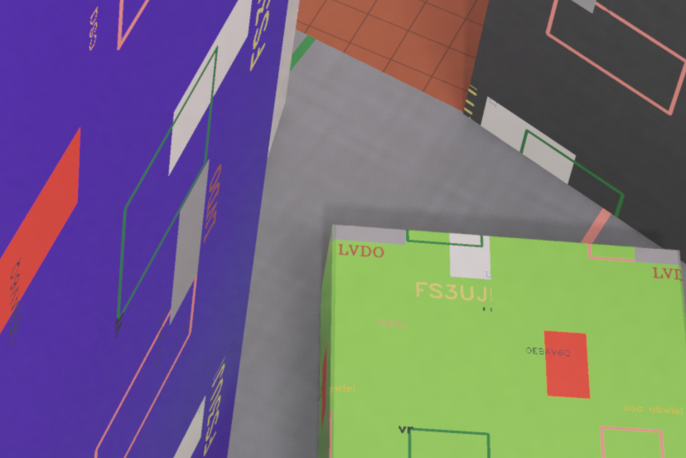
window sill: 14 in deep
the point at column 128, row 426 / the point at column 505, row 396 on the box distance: 5.6 in
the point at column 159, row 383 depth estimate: 17.4 in
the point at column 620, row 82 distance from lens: 23.2 in
